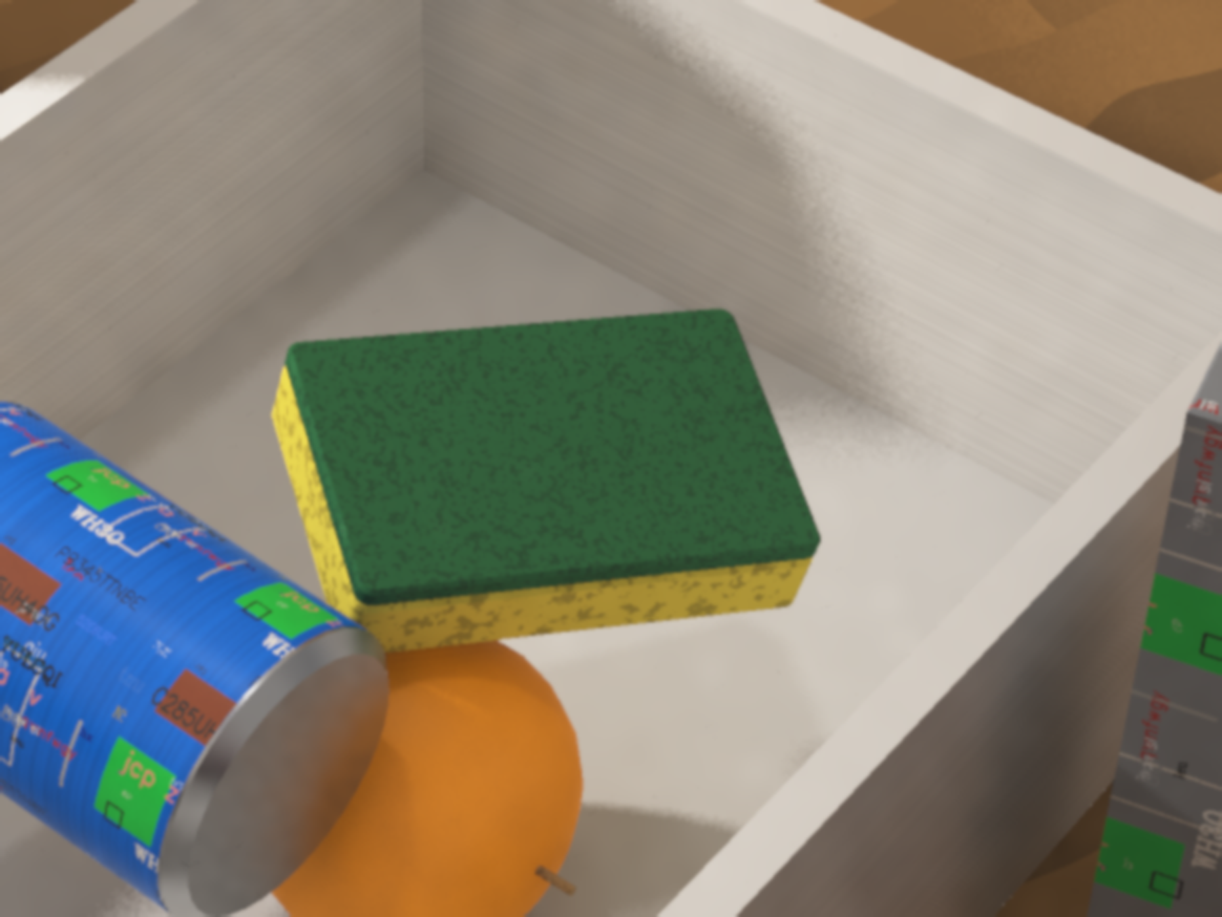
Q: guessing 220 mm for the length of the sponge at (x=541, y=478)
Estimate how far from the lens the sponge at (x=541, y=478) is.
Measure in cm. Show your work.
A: Real size ≈ 11.7 cm
Endpoints: (298, 502), (785, 448)
Size in the image = sqrt((785 - 298)^2 + (502 - 448)^2) = 490 px
Focal length ≈ 3530 px
Distance = focal length * real size / size in the image = 3530 * 11.7 / 490 = 84.3 cm
